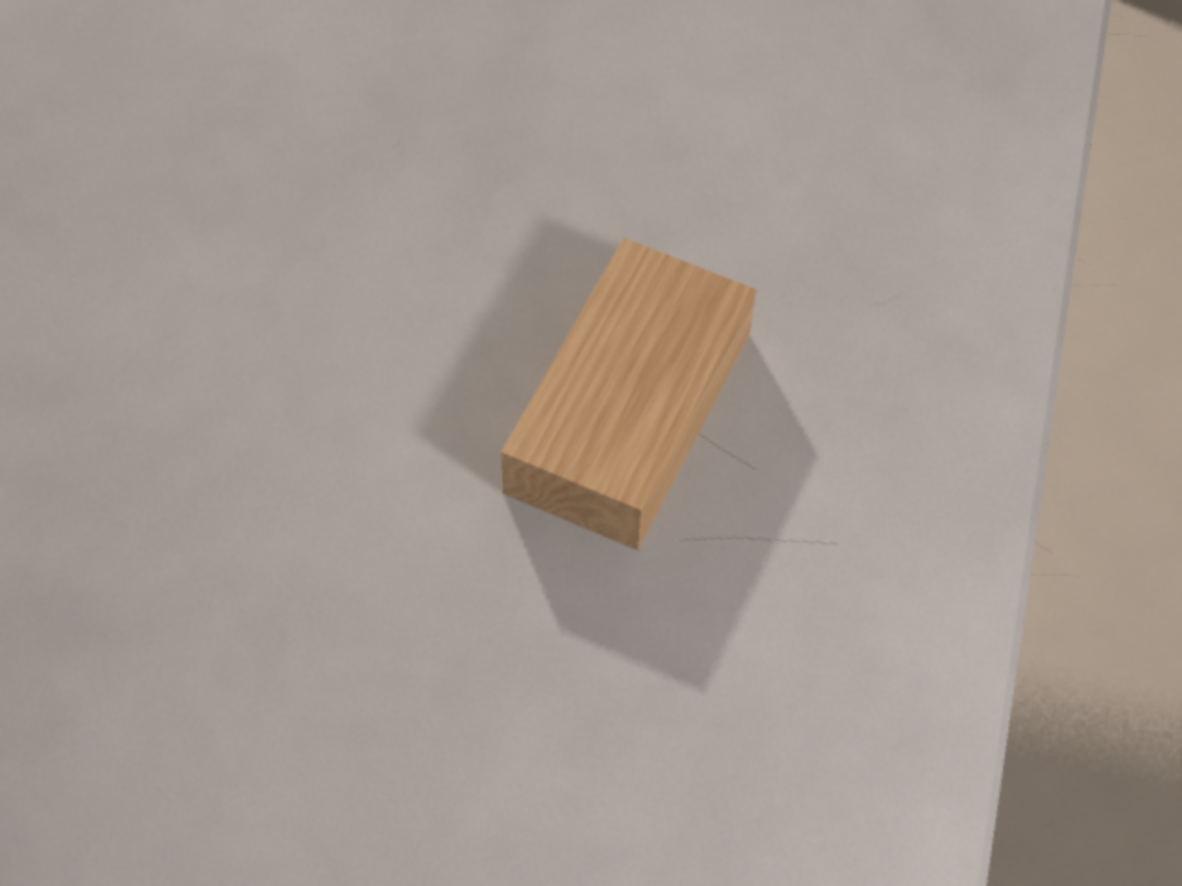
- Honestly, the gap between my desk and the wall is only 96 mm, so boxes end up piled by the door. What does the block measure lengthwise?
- About 69 mm.
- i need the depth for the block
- About 512 mm.
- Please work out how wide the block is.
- About 37 mm.
